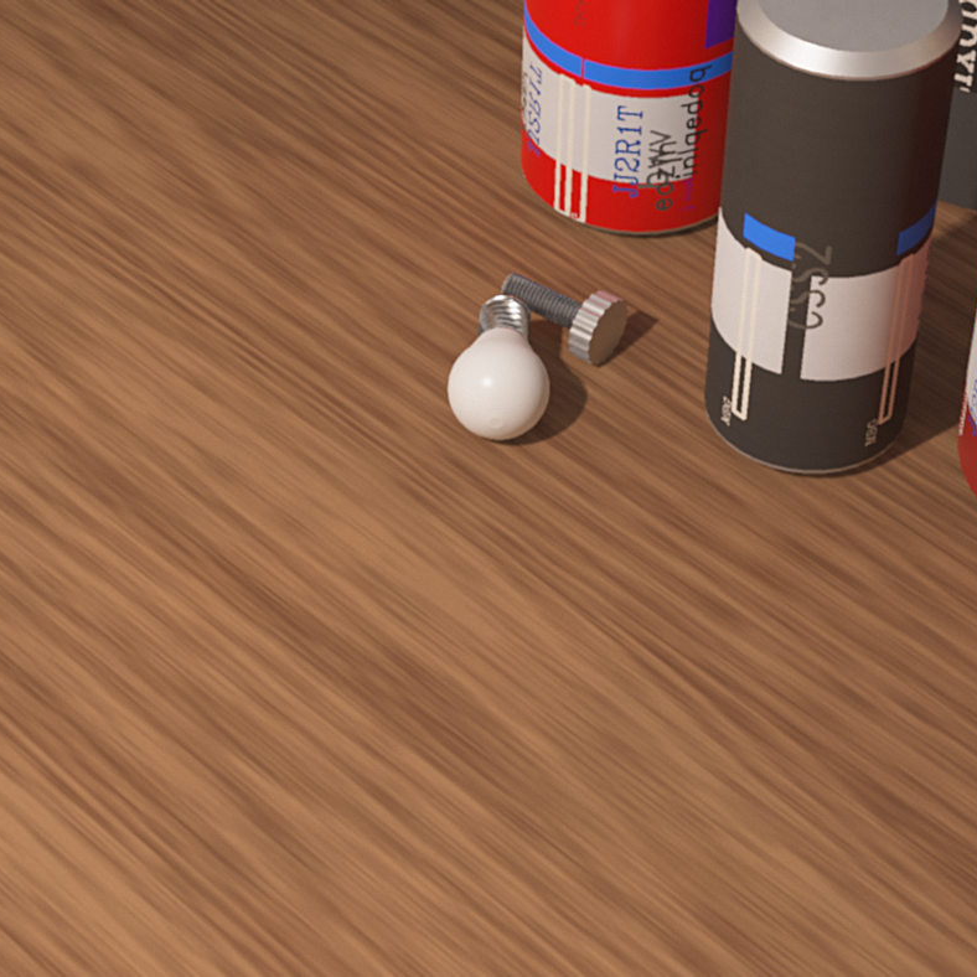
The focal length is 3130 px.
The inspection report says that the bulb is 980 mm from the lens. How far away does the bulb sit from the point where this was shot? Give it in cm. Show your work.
Distance = 98.0 cm (from the question)
So the depth is 98.0 cm.
